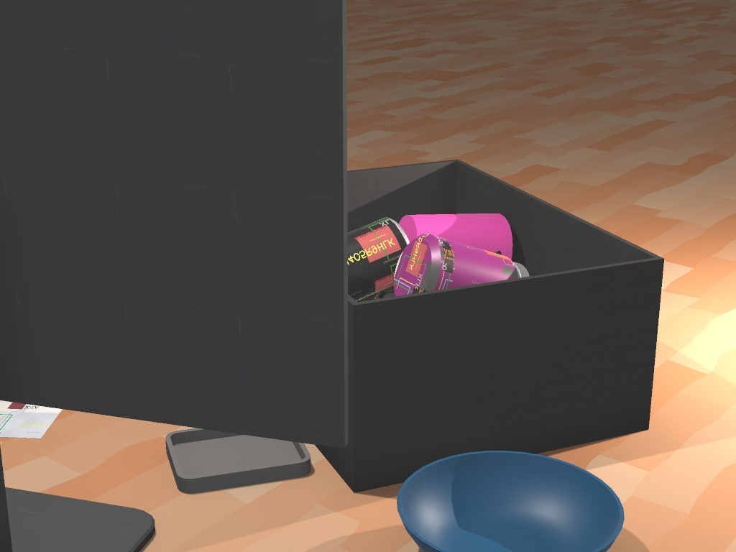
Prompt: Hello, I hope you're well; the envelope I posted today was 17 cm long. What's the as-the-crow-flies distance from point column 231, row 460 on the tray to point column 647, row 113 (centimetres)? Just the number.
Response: 169.8

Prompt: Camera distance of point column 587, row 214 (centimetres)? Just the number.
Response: 176.9

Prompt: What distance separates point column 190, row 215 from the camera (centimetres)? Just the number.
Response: 74.4

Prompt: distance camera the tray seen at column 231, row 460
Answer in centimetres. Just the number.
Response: 103.4

